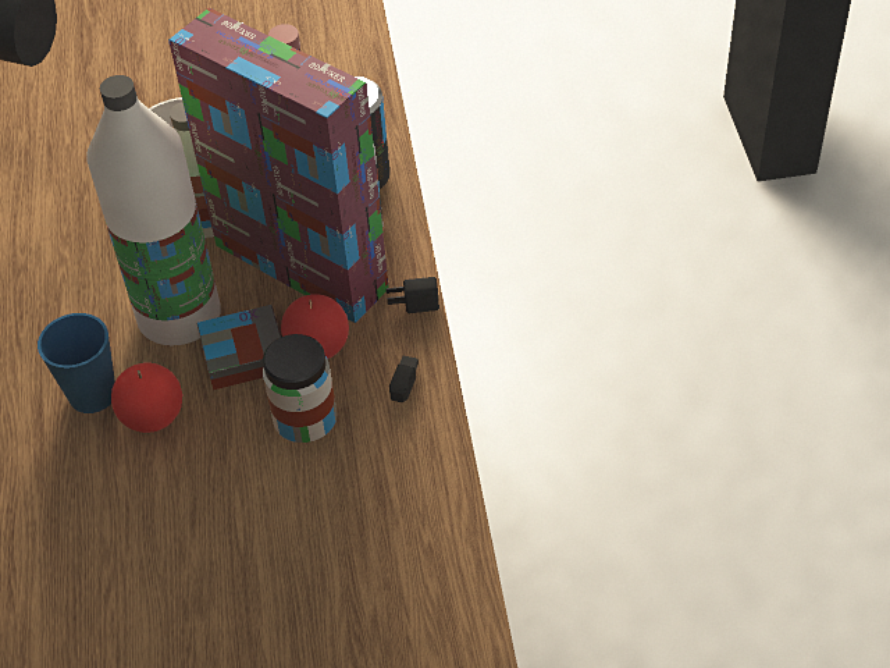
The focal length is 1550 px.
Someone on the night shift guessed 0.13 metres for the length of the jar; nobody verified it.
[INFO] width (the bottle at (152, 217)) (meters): 0.08
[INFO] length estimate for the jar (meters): 0.11
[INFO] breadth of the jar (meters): 0.06
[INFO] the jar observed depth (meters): 1.43
